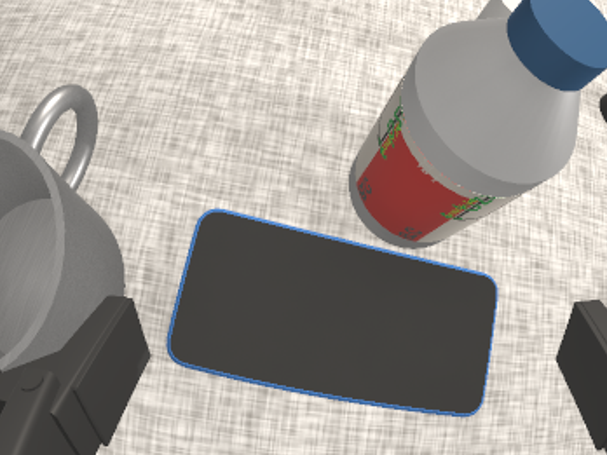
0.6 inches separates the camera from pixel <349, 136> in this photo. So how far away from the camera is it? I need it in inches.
I think there's been a mix-up: it looks like 9.1 inches, not 0.6 inches.
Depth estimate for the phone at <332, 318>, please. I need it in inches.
around 7.8 inches
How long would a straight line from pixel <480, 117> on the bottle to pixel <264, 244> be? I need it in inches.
around 4.5 inches
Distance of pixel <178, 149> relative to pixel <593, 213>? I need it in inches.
around 9.6 inches
